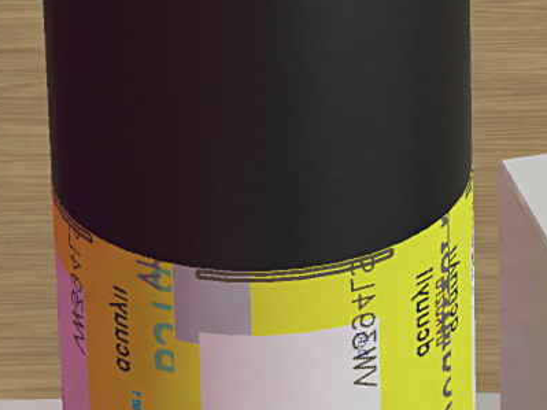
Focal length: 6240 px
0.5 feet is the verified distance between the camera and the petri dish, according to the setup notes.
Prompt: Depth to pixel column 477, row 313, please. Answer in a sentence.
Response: The range from the camera to pixel column 477, row 313 is 9 feet.

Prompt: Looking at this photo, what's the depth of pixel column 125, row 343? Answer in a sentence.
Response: Pixel column 125, row 343 is at a depth of 4.2 feet.

